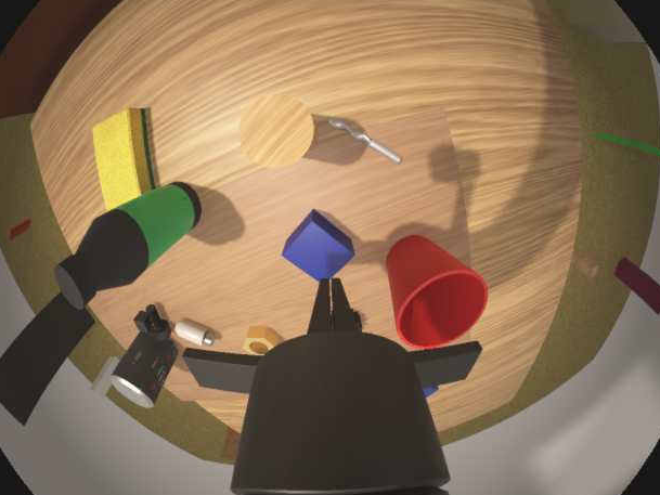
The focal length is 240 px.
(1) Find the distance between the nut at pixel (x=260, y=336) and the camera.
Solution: approx. 0.257 meters
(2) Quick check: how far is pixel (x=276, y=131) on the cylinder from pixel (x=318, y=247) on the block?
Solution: approx. 0.105 meters
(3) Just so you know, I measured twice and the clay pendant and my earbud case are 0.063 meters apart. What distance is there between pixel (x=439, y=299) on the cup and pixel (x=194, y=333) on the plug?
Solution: approx. 0.289 meters
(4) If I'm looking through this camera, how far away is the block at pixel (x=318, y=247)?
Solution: approx. 0.192 meters
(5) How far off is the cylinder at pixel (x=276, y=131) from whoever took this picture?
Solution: approx. 0.105 meters
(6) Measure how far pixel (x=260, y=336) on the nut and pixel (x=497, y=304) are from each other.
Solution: approx. 0.325 meters
